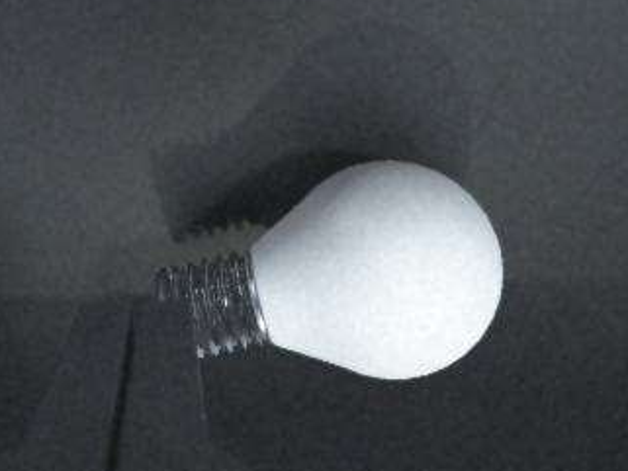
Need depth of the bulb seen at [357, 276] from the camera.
0.122 meters.
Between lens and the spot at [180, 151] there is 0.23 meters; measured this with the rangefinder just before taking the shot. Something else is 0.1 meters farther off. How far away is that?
0.33 meters.
